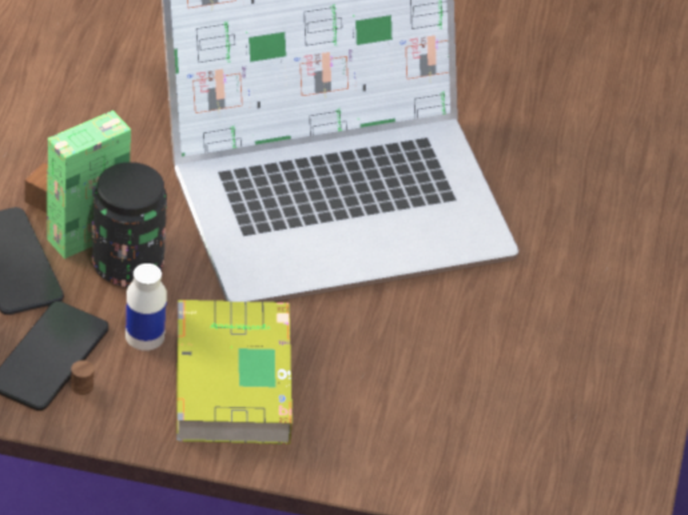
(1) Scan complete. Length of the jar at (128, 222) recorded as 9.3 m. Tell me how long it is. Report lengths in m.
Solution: Roughly 0.15 m. The 9.3 m figure must have the wrong number or unit.
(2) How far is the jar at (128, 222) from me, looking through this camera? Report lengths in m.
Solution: 3.76 m
